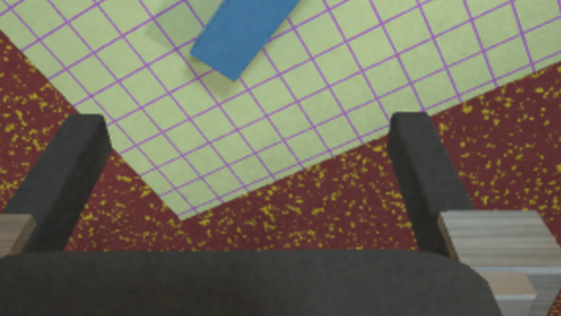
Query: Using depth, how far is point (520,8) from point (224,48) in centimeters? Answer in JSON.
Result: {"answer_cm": 16.3}
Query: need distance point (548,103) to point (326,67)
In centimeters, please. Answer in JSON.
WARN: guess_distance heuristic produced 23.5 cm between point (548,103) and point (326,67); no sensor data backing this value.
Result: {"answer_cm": 14}
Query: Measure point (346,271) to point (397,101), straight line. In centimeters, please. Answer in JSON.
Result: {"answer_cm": 21.7}
